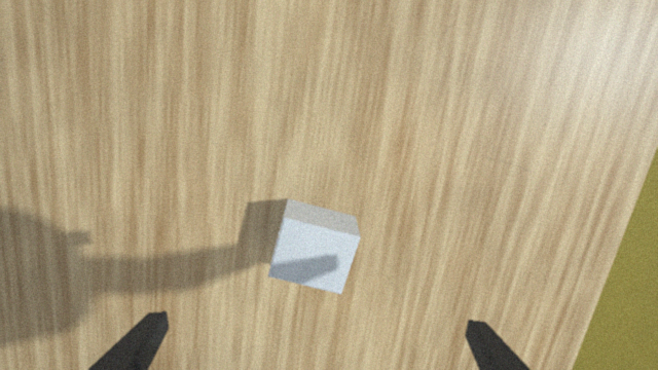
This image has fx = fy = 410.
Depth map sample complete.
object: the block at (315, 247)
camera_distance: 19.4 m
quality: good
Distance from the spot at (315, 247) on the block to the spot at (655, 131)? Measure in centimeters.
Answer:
Approx. 18.4 cm.
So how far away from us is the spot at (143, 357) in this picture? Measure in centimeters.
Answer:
Approx. 11.9 cm.
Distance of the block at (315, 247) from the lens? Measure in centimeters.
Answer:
Roughly 19.4 cm. The 19.4 m figure must have the wrong number or unit.
